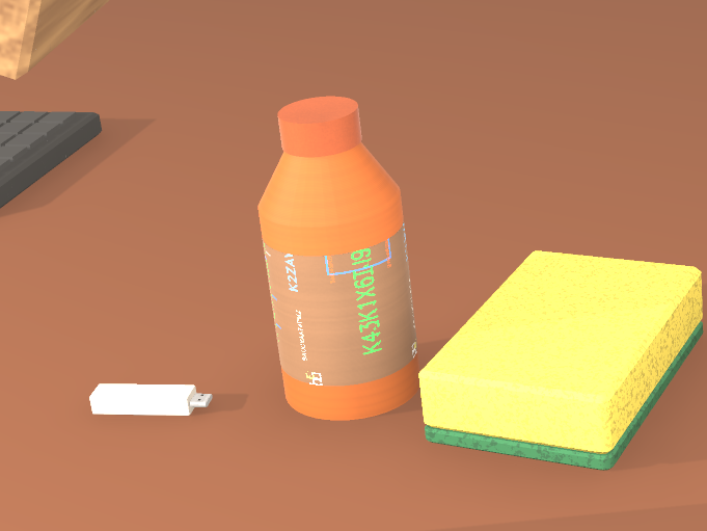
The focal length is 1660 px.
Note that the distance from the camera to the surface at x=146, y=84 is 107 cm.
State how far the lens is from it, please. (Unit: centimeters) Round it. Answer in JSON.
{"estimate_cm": 107}

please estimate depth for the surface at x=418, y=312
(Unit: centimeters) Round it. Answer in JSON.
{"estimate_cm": 72}

